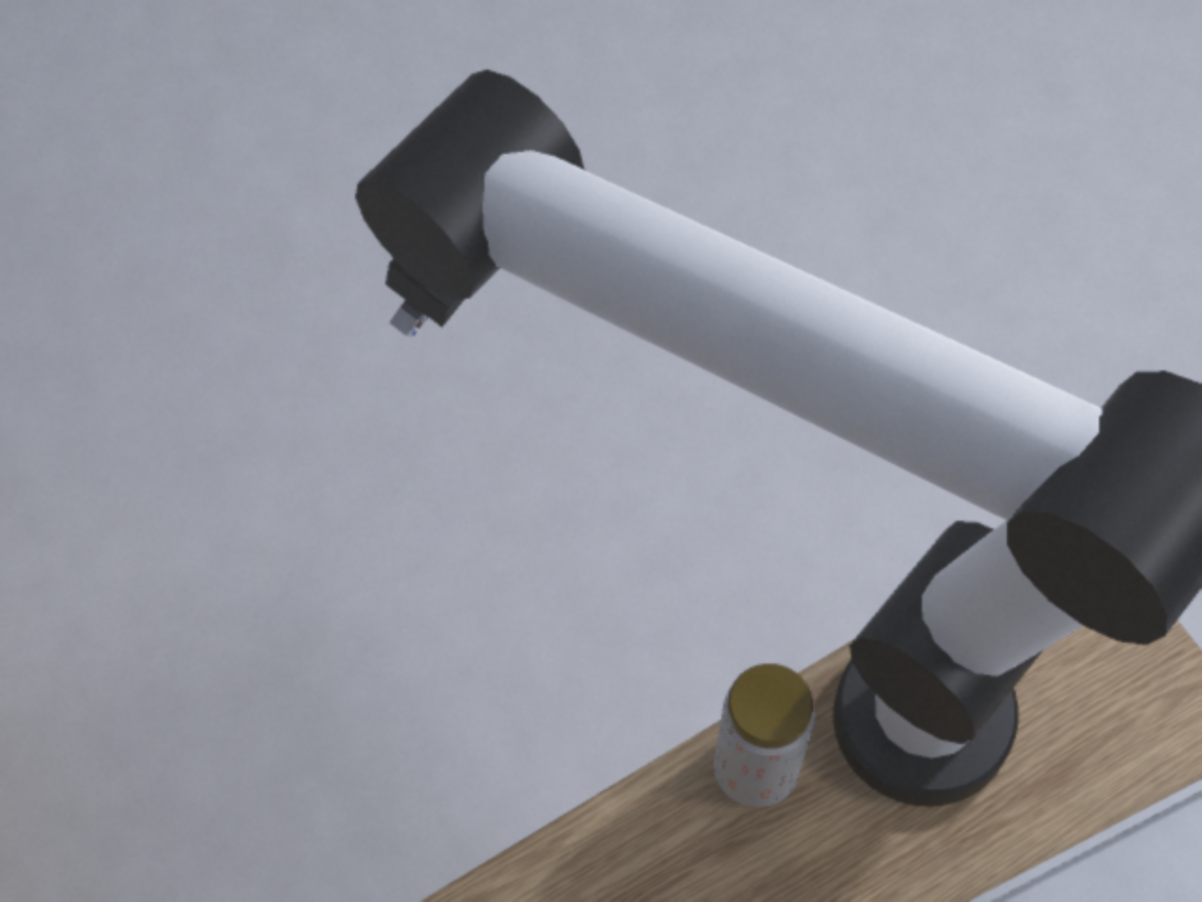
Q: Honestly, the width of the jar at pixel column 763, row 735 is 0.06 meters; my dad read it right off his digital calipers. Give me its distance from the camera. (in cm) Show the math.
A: Real span ≈ 6.0 cm (as stated)
Endpoints: (720, 724), (806, 745)
Apparent span = √((806 − 720)² + (745 − 724)²) = 89 px
Focal length ≈ 2190 px
Depth = focal length × real span / apparent span = 2190 × 6.0 / 89 = 147.6 cm
